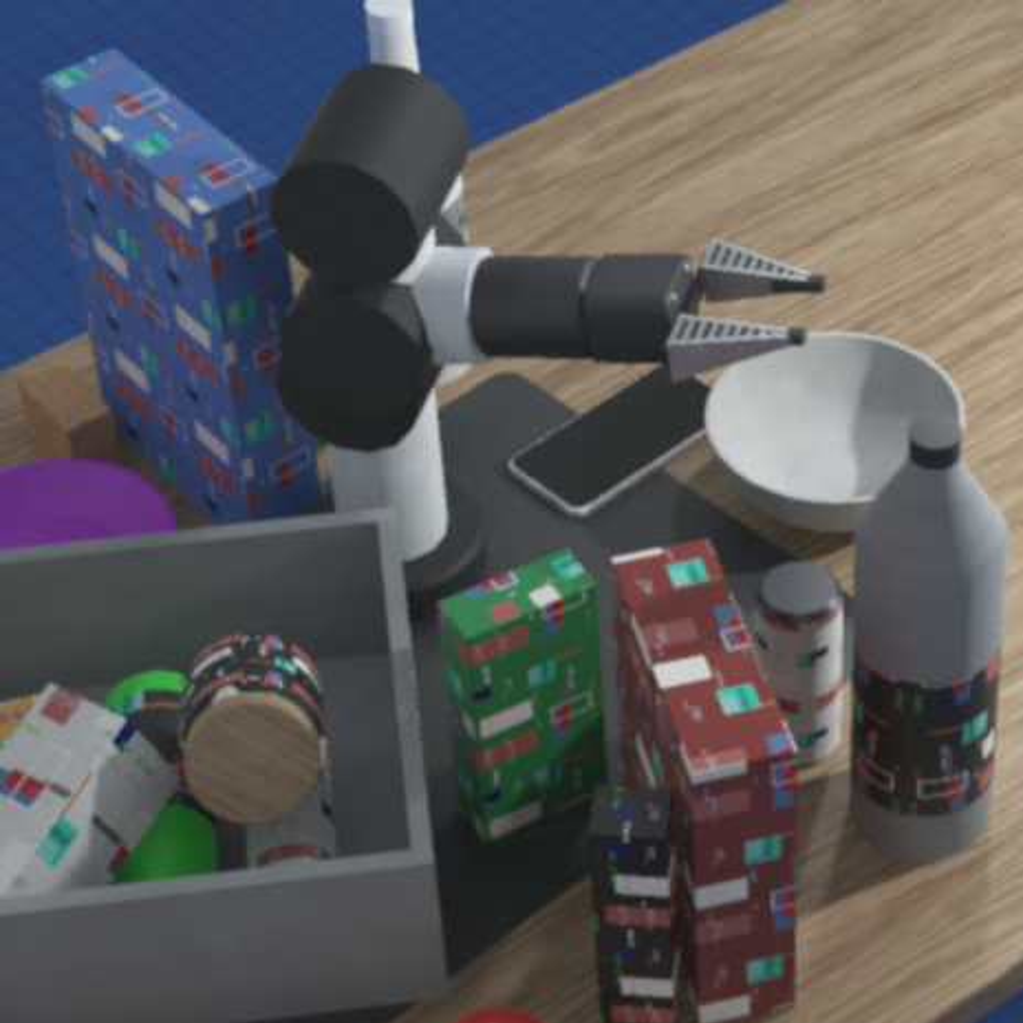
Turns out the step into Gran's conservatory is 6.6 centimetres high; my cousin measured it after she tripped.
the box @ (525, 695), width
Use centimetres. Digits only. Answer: 9
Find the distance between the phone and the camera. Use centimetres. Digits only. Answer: 222
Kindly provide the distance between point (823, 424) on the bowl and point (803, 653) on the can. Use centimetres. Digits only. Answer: 33
